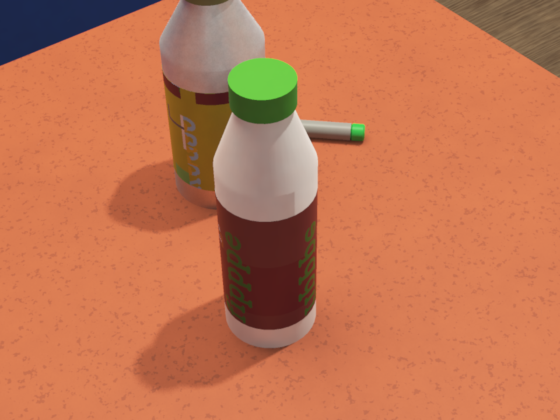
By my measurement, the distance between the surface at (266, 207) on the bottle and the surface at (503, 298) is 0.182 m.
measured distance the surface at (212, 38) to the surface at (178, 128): 0.071 m
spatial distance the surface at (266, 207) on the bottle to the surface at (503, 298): 0.182 m
